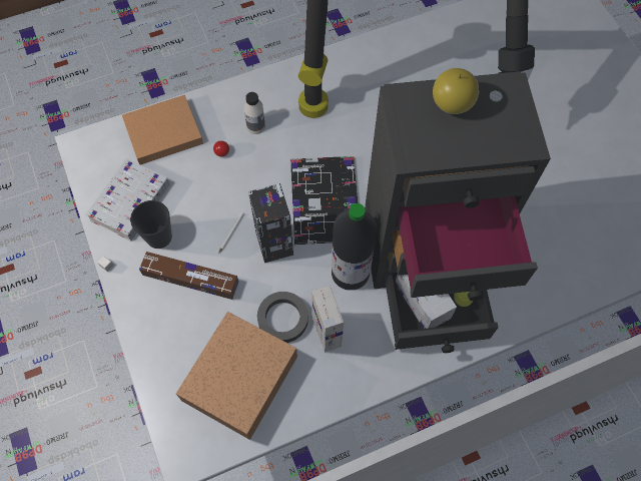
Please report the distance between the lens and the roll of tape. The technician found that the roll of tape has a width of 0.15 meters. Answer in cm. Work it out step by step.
Actual size ≈ 15.0 cm (given)
Edges: (262, 303), (306, 326)
Apparent size = √((306 − 262)² + (326 − 303)²) = 50 px
Focal length ≈ 720 px
Depth = focal length × actual size ÷ apparent size = 720 × 15.0 ÷ 50 = 216.0 cm
